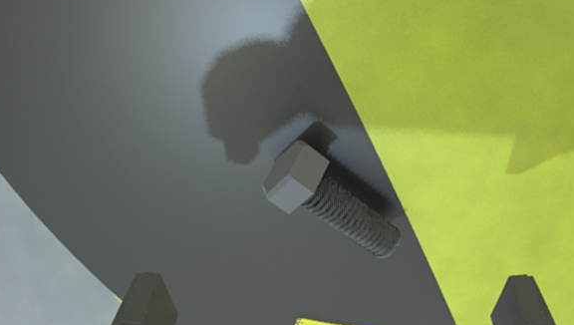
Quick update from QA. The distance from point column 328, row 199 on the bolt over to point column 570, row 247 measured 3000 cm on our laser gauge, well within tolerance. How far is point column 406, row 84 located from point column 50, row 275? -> 61.8 cm
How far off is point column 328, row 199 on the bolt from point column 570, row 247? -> Roughly 14.1 cm. The 3000 cm figure must have the wrong number or unit.
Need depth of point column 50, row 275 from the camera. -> 54.3 cm
